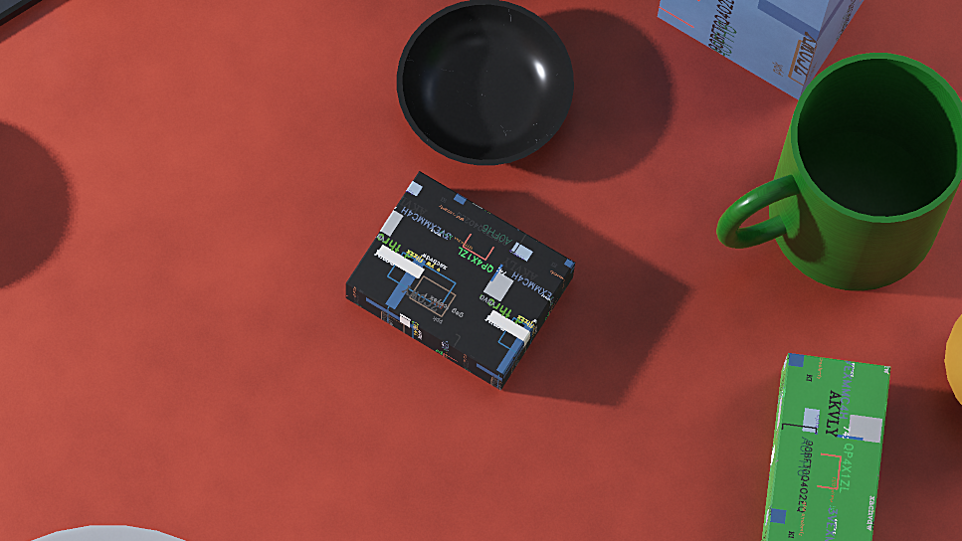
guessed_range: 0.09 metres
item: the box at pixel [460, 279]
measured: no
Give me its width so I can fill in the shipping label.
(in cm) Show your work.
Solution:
Distance ≈ 189.0 cm
Edge pixels: (379, 232), (540, 327)
Apparent size = sqrt((540 - 379)^2 + (327 - 232)^2) = 187 px
Focal length ≈ 3910 px
Real size = distance * apparent size / focal length = 189.0 * 187 / 3910 = 9.0 cm
